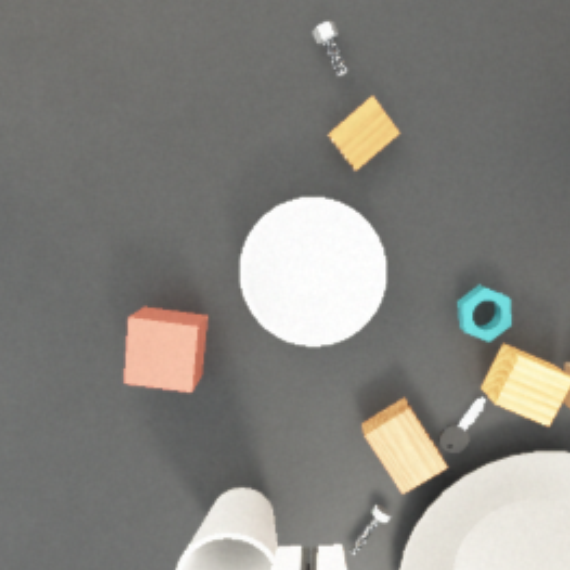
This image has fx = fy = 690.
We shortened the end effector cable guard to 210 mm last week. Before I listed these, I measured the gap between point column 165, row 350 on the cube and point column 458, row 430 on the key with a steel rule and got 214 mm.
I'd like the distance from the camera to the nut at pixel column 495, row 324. 464 mm
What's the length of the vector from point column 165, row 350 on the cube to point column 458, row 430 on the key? 214 mm
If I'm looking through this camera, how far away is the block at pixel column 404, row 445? 461 mm
